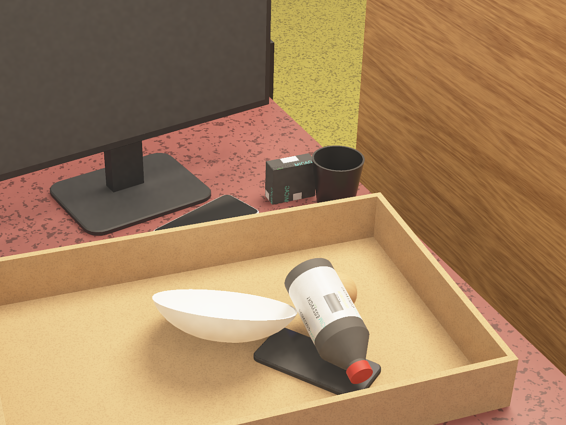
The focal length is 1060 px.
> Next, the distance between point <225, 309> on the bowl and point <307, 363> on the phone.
0.16 metres
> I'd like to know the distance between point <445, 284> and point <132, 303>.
0.43 metres
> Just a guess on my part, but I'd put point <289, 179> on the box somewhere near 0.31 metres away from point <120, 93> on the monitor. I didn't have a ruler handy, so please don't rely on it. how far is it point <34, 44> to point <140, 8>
0.17 metres
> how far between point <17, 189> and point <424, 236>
0.76 metres
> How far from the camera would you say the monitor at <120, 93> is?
1.6 metres
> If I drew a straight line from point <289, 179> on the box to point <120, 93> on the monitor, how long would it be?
0.29 metres
